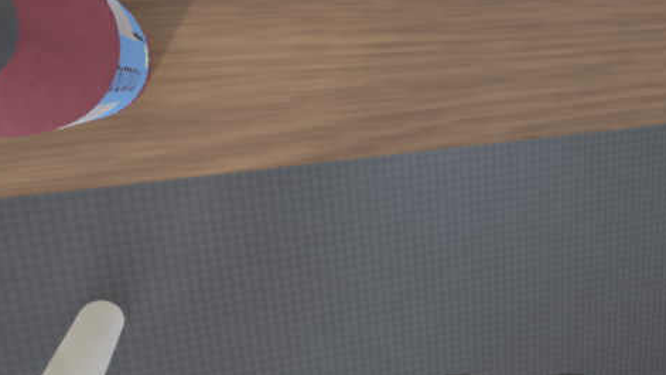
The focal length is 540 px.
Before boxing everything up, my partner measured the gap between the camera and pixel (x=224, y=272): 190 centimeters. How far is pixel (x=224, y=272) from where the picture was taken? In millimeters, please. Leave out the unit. 1900
